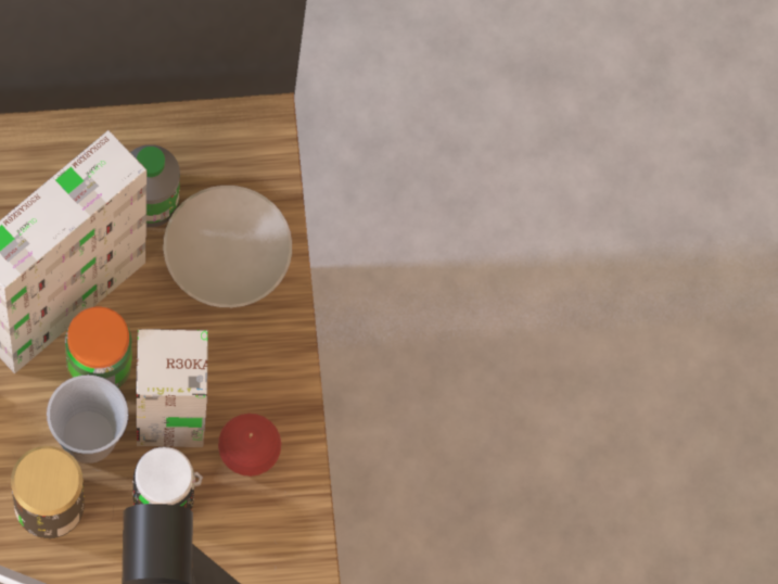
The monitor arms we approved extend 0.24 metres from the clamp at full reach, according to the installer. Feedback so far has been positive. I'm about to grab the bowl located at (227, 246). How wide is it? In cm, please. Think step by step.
Depth ~ 359.7 cm
Endpoints: (164, 246), (291, 246)
Size in pixels = 291 - 164 = 127 px
Focal length ~ 3350 px
True size = depth * size in pixels / focal length = 359.7 * 127 / 3350 = 13.6 cm
